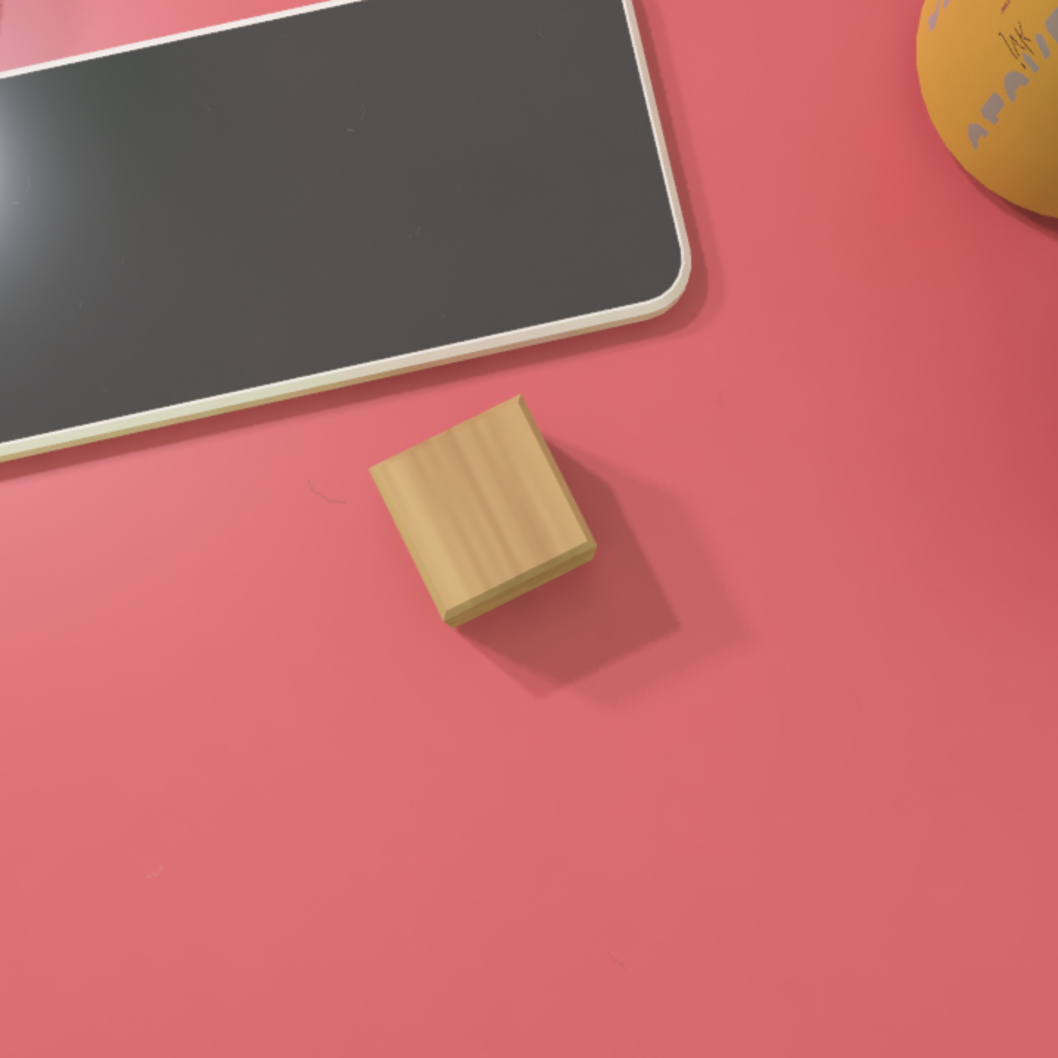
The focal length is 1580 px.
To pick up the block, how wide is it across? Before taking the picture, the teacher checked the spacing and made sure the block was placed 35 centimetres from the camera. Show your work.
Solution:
Distance = 35.0 cm (from the question)
Edges: (409, 549), (560, 474)
Span in the image = sqrt((560 - 409)^2 + (549 - 474)^2) = 169 px
True span = distance * span in the image / focal length = 35.0 * 169 / 1580 = 3.7 cm
